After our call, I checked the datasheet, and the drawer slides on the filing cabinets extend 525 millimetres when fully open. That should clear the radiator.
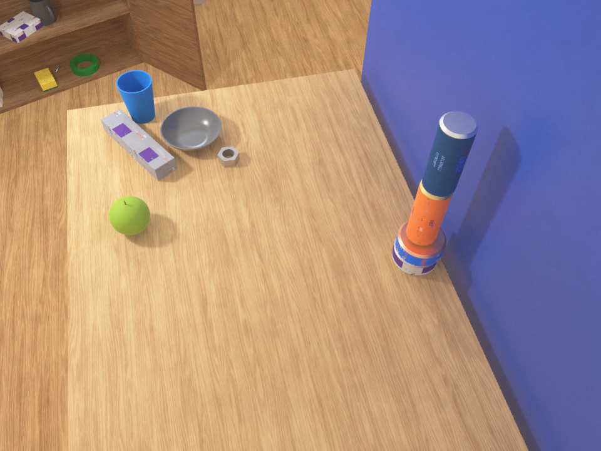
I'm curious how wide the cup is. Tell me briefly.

The width of the cup is 64 millimetres.

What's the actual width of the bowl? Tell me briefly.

The width of the bowl is 127 millimetres.

